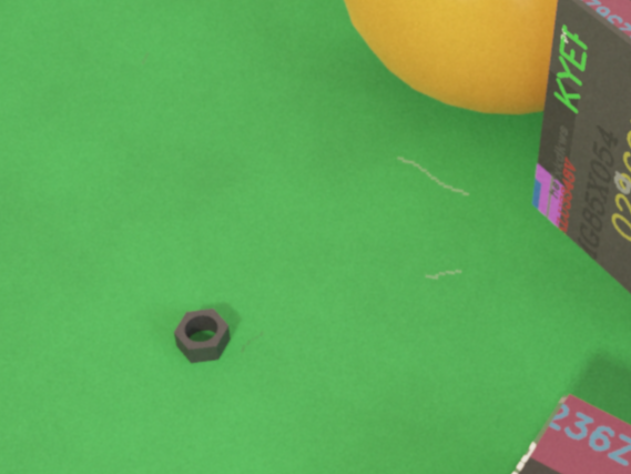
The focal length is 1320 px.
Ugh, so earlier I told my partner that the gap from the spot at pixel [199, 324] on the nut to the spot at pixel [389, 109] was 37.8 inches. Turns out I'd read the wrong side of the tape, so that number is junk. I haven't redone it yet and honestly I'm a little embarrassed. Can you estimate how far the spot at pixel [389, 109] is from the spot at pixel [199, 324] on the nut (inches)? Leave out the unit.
3.1

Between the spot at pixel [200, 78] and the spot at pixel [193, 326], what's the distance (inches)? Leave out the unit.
3.1

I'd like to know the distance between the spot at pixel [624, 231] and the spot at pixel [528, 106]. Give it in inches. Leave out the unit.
1.5

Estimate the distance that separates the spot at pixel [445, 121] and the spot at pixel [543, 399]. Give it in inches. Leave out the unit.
3.2

